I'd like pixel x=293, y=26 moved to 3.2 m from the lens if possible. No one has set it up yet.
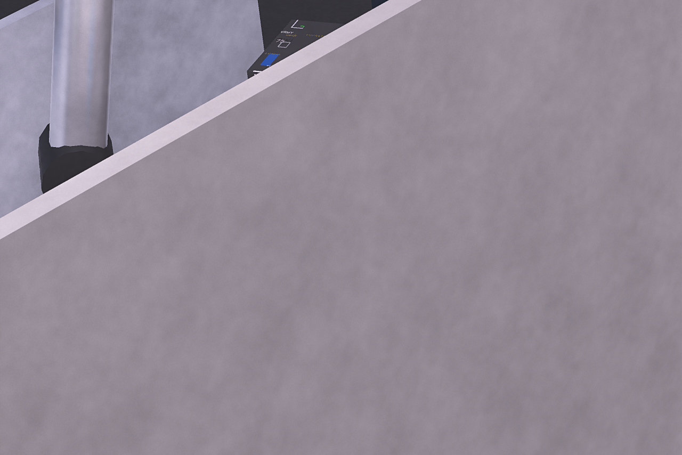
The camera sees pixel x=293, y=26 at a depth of 2.74 m.
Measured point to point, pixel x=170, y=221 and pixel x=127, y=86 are 1.42 m apart.
